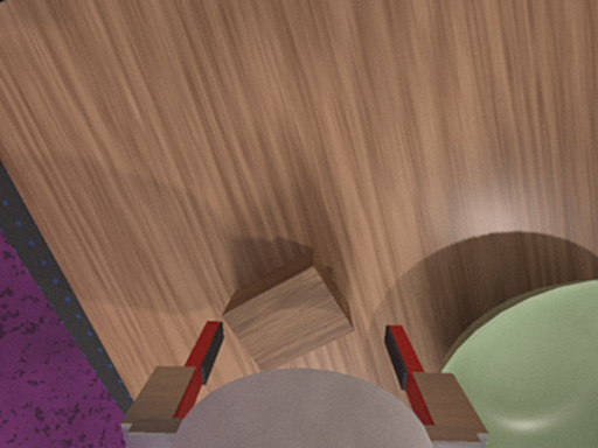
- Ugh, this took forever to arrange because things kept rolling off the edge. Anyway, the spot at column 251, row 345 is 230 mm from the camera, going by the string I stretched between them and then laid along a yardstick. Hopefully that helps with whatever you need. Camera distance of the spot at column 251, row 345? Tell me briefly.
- It's 230 mm, as stated.
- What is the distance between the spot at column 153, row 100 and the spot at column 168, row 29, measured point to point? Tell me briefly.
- 50 mm
